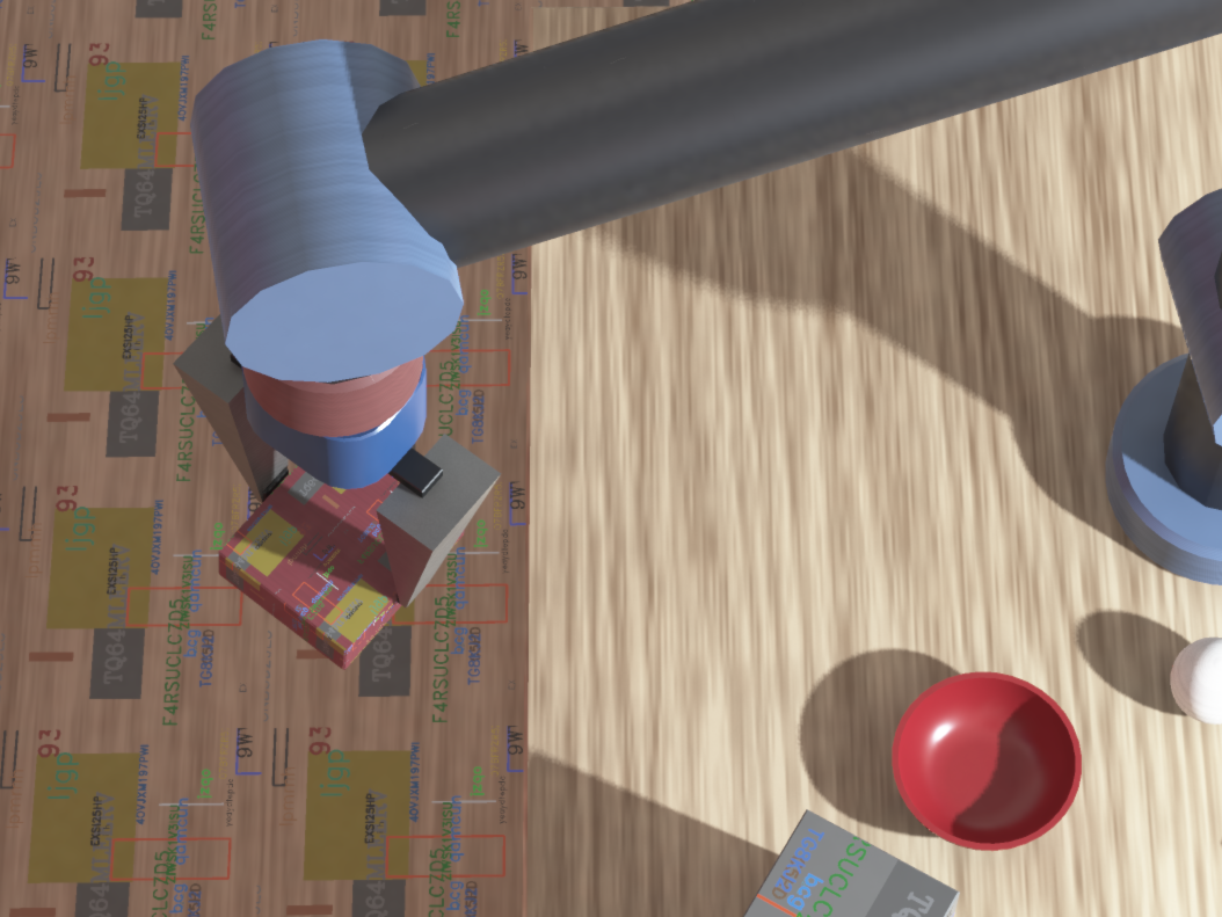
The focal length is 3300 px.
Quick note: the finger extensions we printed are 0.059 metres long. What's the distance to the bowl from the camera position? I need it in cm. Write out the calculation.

Real size ≈ 8.5 cm
Edge pixels: (892, 761), (1081, 761)
Size in pixels = 1081 − 892 = 189 px
Depth = focal length × real size / size in pixels = 3300 × 8.5 / 189 = 148.4 cm
